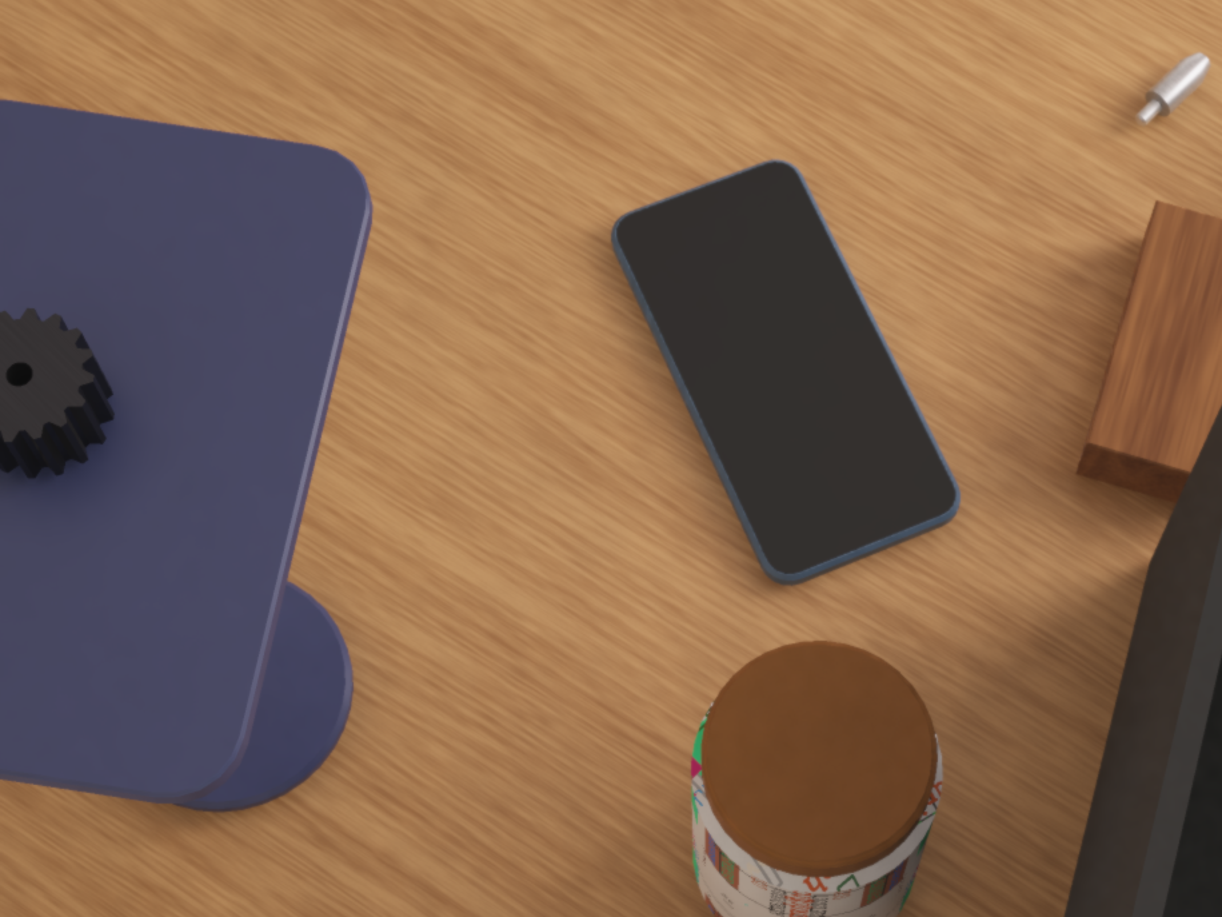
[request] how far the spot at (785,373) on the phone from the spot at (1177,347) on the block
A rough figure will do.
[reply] 0.14 m.
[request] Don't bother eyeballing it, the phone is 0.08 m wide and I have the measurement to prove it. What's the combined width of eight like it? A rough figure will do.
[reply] 0.64 m.
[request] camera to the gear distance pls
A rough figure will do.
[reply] 0.66 m.
